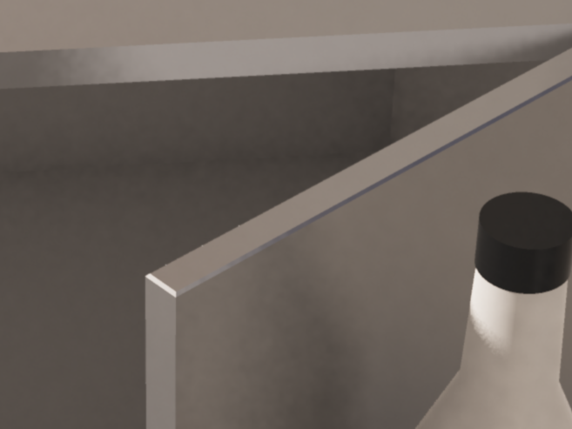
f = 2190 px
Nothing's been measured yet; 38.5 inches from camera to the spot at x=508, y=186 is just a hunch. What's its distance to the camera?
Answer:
30.3 inches
